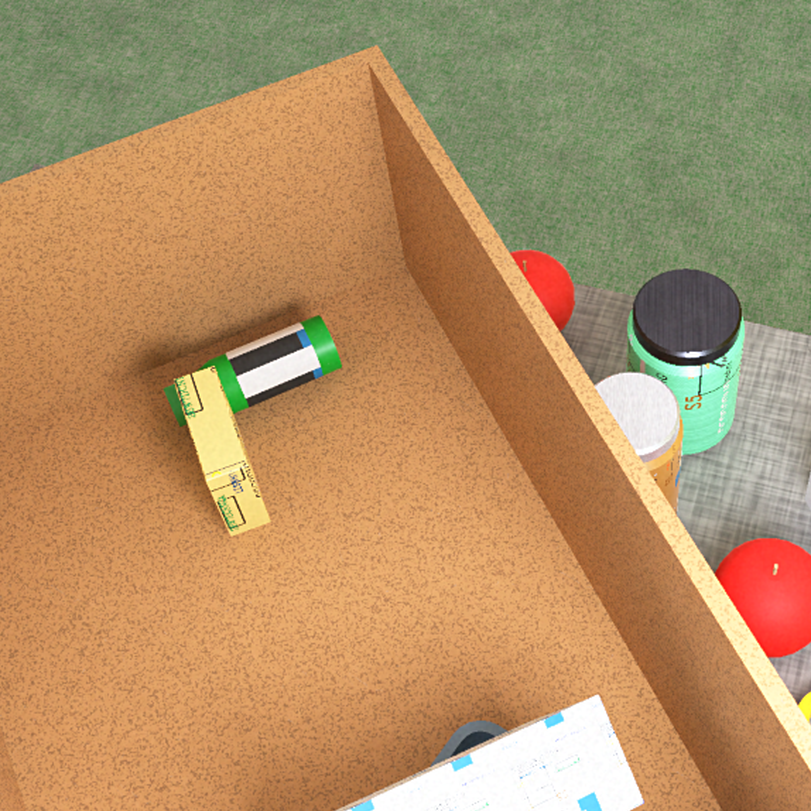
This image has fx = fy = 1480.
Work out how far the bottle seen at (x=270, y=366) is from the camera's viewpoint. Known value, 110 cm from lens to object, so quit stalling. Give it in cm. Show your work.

Depth ≈ 110.0 cm (as stated)
No estimate is needed, so the answer is 110.0 cm.
